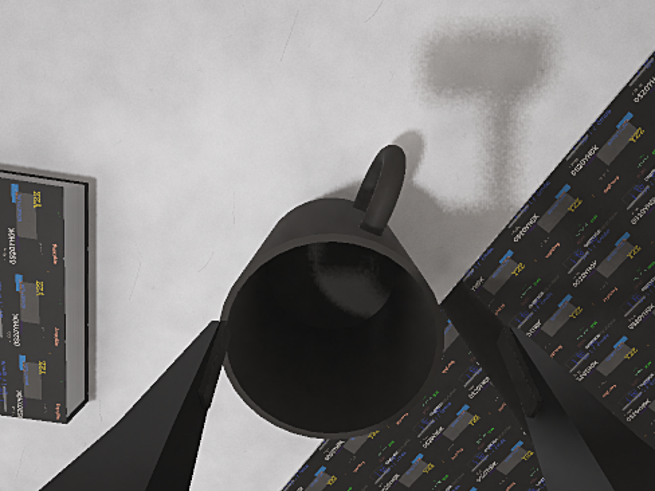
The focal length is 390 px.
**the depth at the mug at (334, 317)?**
25.3 centimetres

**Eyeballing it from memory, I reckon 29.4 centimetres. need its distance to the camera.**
25.3 centimetres

